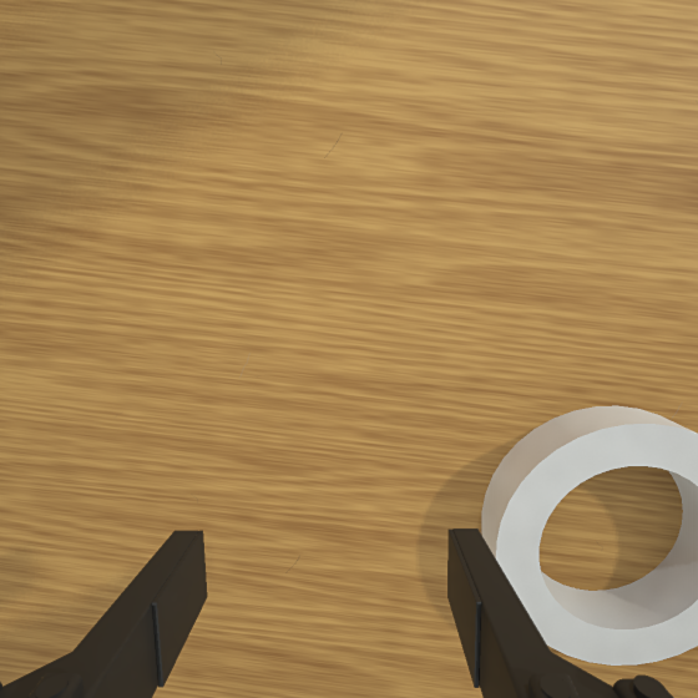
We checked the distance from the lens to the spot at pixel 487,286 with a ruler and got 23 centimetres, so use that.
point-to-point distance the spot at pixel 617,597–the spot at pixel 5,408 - 36 centimetres.
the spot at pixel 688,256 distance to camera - 22 centimetres.
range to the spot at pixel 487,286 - 23 centimetres.
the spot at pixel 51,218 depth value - 23 centimetres.
